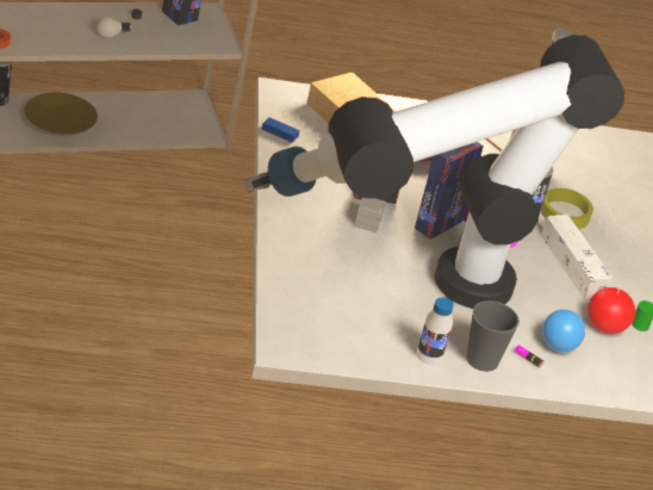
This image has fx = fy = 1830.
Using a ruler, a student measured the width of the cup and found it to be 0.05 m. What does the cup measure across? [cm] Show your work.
Physical size = 5.0 cm (your figure)
Answer: 5.0 cm
